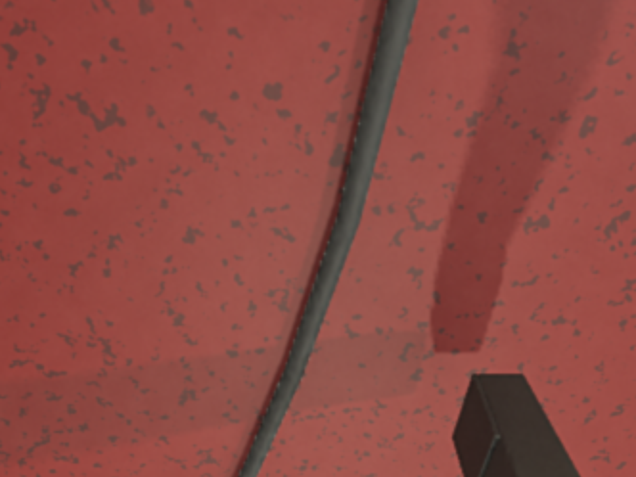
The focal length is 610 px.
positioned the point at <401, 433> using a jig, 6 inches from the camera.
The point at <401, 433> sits 6 inches from the camera.
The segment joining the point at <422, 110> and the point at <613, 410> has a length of 3.7 inches.
